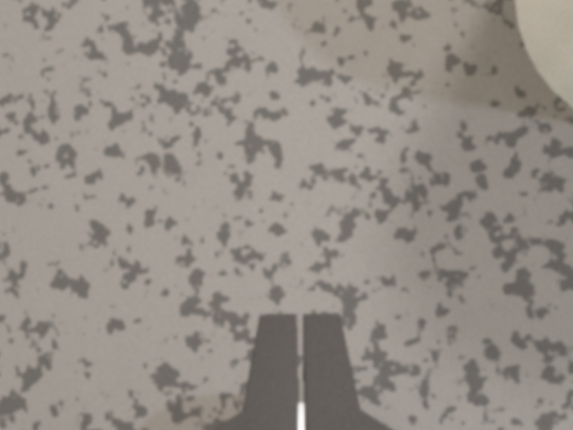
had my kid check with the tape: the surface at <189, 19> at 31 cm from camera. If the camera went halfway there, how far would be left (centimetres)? 15.5 cm
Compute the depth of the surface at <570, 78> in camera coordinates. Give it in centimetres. ~27.6 cm
